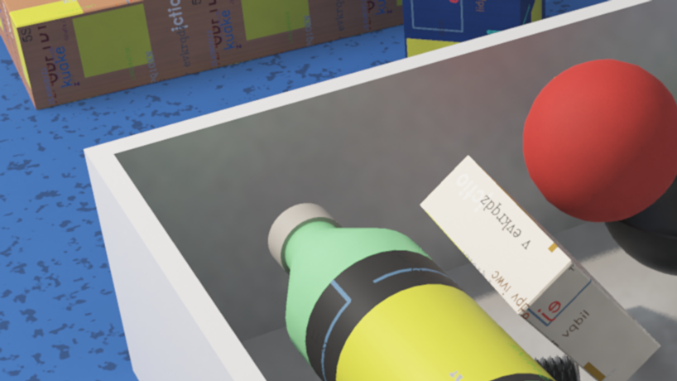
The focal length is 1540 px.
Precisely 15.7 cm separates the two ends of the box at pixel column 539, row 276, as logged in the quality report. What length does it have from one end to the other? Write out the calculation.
Actual span ≈ 15.7 cm, as given
There's nothing to calculate: the length is 15.7 cm.
